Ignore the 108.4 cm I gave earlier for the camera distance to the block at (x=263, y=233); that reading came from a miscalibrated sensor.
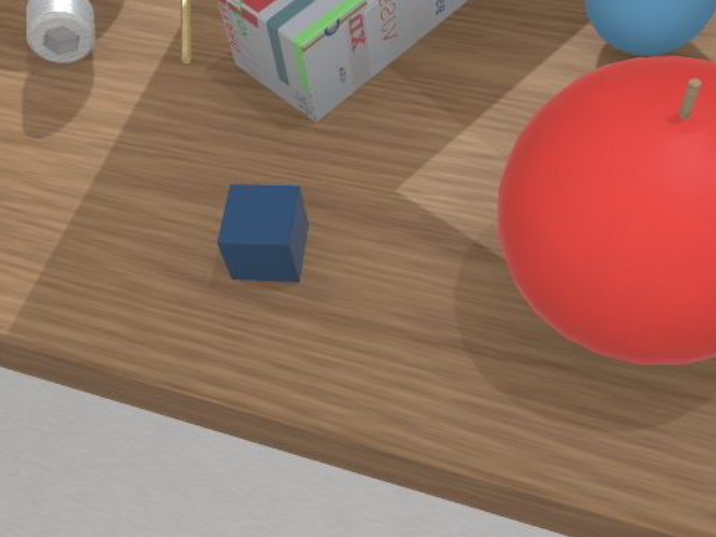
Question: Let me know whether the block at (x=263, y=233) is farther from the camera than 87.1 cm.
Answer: No.

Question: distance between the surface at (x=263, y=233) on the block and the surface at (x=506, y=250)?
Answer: About 7.2 cm, straight-line.

